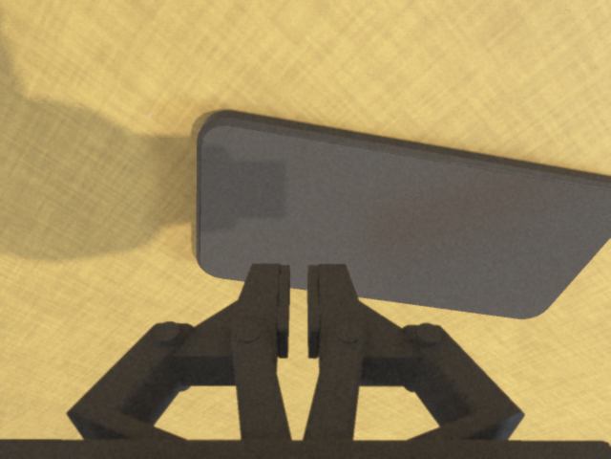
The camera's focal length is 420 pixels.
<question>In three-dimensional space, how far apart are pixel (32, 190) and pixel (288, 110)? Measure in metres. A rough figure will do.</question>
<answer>0.11 metres</answer>
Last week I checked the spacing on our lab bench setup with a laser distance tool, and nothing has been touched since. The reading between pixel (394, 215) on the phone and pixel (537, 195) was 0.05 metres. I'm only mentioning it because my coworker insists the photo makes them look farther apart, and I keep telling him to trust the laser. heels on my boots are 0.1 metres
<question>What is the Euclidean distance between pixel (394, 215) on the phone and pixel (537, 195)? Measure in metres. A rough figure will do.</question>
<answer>0.05 metres</answer>
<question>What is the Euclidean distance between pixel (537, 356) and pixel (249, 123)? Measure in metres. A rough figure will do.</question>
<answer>0.2 metres</answer>
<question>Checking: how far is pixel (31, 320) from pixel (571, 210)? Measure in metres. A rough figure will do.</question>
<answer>0.26 metres</answer>
